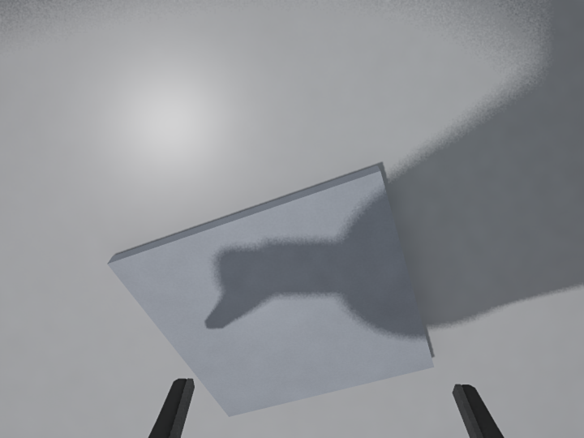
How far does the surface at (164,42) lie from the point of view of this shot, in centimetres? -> 10.2
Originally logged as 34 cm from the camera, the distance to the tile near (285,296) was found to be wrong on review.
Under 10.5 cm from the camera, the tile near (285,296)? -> Nope.
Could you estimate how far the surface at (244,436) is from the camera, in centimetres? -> 20.1
